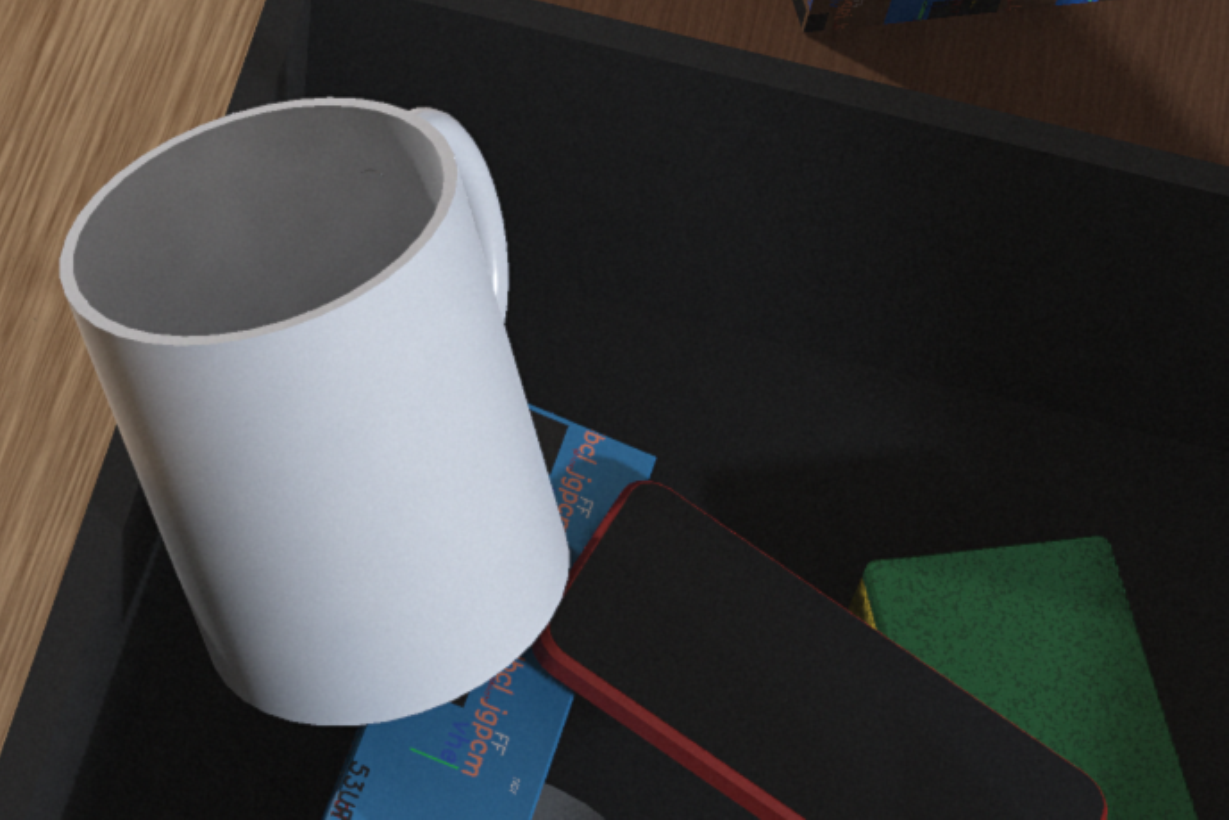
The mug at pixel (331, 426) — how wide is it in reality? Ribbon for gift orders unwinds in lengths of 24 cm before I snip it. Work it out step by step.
Depth ≈ 64.7 cm
Opposite edges: (143, 485), (508, 339)
Apparent size = sqrt((508 - 143)^2 + (485 - 339)^2) = 393 px
Focal length ≈ 2920 px
Physical size = depth * apparent size / focal length = 64.7 * 393 / 2920 = 8.7 cm
